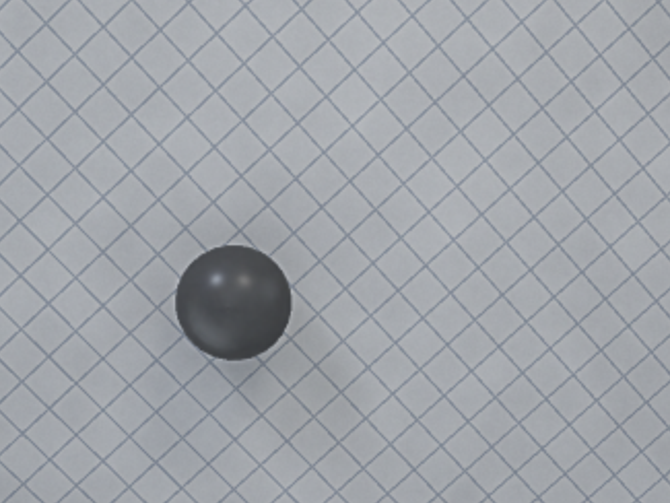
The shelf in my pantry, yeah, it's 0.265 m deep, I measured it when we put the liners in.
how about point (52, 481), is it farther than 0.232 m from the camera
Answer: yes
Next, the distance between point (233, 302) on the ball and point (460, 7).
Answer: approx. 0.143 m
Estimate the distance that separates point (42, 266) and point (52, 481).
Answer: approx. 0.086 m
